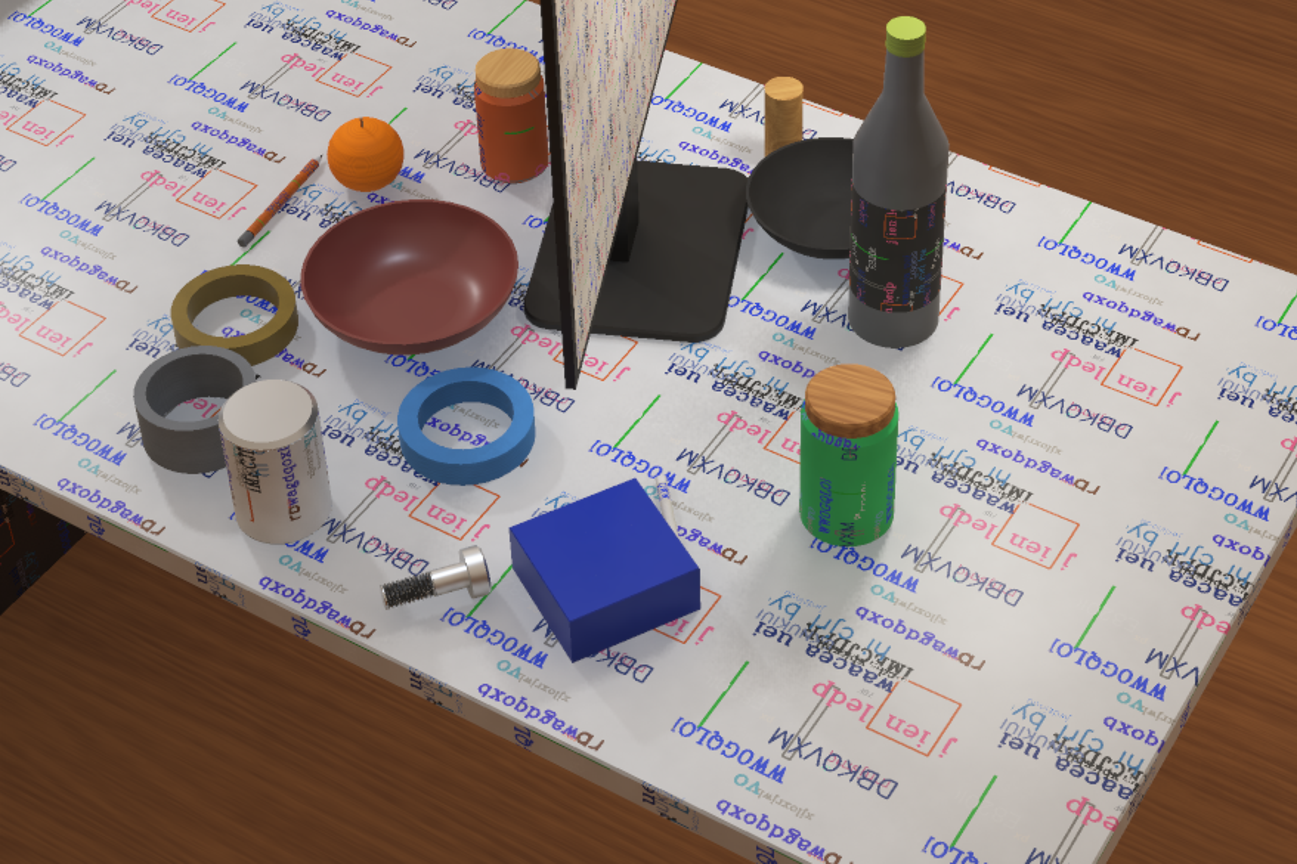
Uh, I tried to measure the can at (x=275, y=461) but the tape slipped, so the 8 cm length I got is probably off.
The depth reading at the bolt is 192 cm.
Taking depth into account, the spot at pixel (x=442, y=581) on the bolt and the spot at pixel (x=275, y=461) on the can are 15 cm apart.
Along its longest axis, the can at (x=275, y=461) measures 12 cm.
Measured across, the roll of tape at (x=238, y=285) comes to 11 cm.
